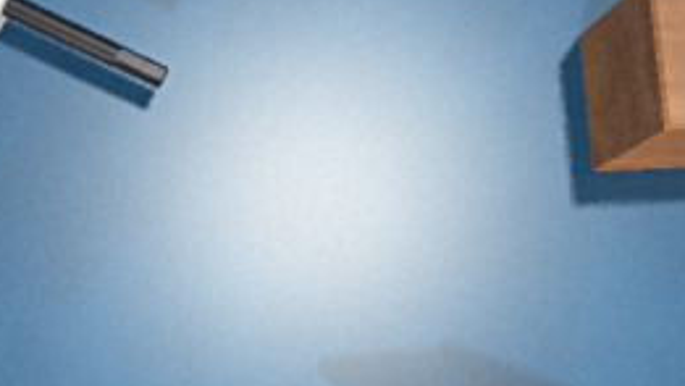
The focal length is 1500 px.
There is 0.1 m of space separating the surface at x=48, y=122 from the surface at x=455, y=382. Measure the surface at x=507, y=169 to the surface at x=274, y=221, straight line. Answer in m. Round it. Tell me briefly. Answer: 0.05 m
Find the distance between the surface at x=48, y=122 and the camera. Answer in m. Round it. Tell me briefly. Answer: Depth: 0.31 m.
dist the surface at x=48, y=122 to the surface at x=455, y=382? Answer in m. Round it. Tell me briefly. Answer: Based on your figure, 0.1 m.
